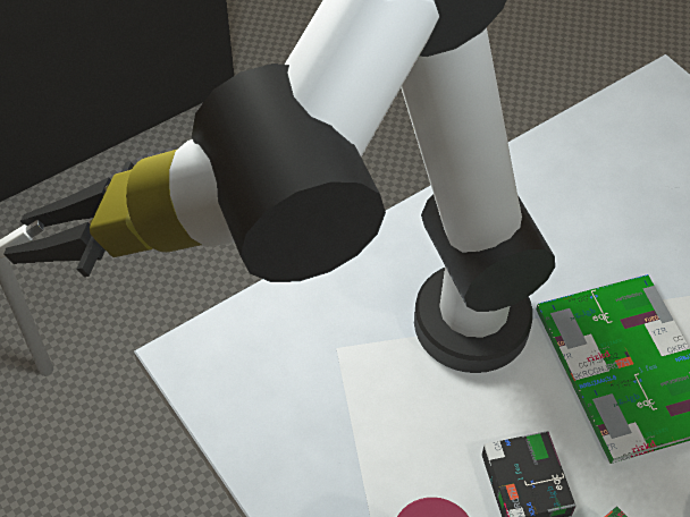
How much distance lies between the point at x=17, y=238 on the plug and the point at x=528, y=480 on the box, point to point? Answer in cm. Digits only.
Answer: 57.4
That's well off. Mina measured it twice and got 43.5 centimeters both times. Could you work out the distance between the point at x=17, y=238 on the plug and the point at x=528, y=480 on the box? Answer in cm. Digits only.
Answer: 43.5
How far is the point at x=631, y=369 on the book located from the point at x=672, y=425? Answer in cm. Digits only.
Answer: 5.8
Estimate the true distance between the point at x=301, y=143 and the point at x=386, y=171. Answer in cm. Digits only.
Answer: 129.3
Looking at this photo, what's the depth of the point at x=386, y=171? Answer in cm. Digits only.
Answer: 182.9
